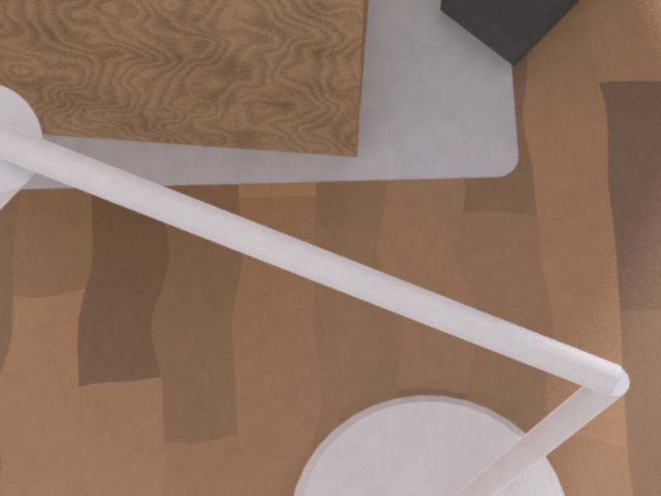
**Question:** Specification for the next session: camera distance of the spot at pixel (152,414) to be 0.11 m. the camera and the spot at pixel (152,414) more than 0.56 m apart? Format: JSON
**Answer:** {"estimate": true}

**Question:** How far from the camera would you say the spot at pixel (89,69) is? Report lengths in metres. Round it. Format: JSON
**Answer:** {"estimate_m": 1.09}

